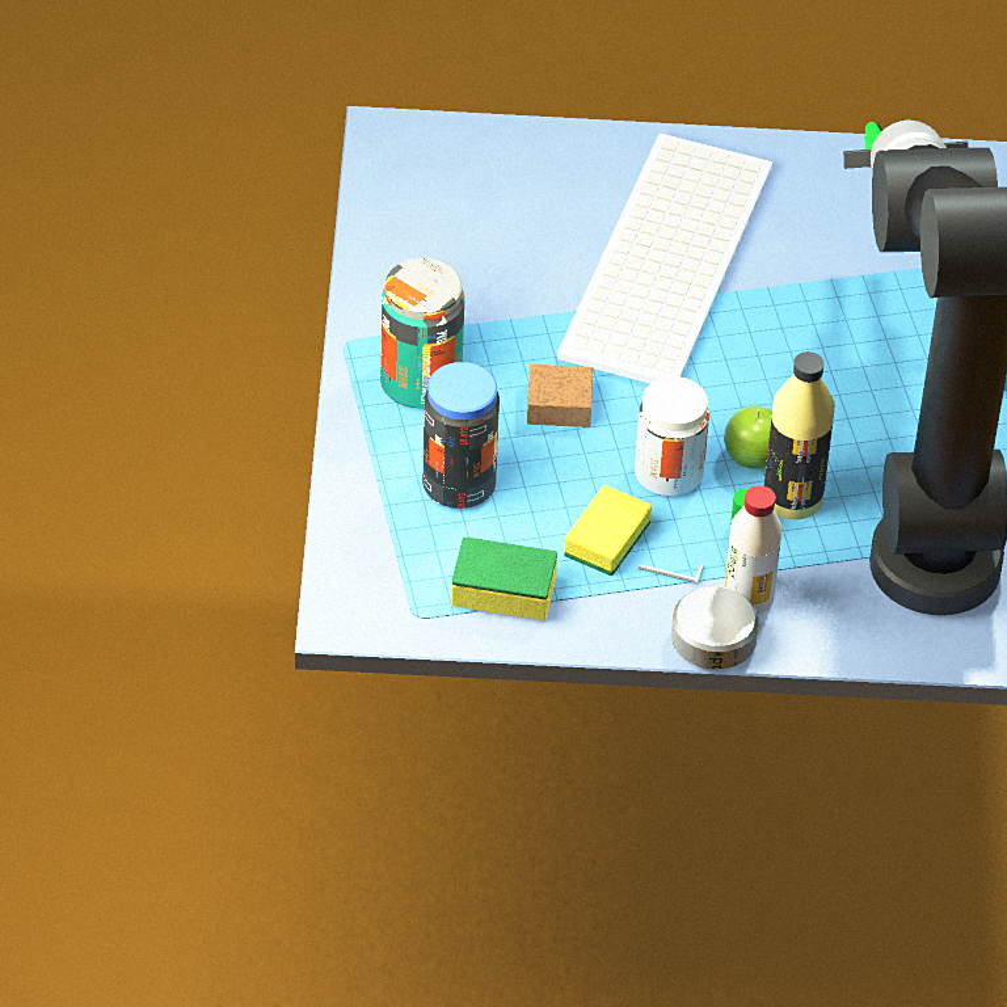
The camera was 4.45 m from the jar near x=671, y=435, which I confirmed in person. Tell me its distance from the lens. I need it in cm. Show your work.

Distance = 445.0 cm (given)
So the depth is 445.0 cm.
